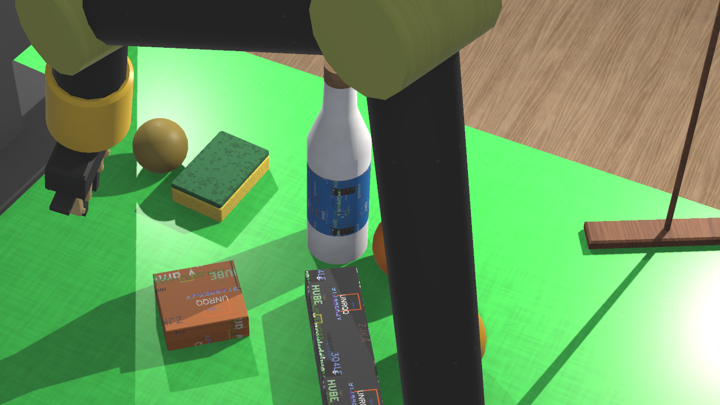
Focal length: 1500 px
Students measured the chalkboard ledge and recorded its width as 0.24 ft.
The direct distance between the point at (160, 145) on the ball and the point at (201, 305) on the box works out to 0.7 ft.
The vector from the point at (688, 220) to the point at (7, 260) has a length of 2.2 ft.
